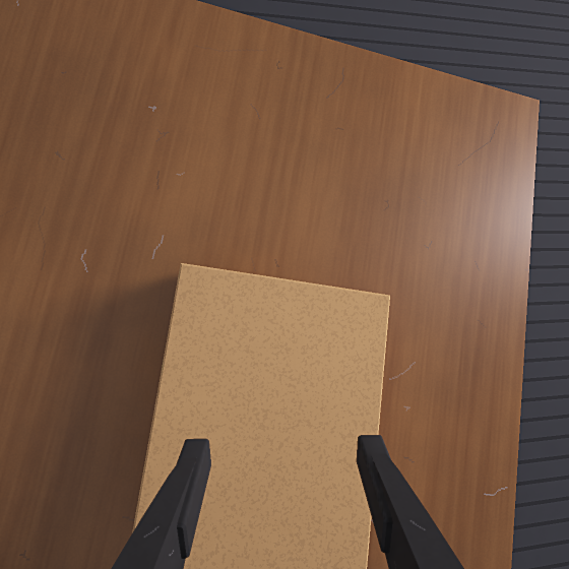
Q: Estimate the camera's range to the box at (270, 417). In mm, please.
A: 123 mm
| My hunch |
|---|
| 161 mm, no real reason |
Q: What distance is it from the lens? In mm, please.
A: 123 mm
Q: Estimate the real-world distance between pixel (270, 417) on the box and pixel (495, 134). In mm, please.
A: 186 mm
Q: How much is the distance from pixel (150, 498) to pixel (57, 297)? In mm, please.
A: 87 mm
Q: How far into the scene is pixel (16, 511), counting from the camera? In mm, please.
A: 126 mm
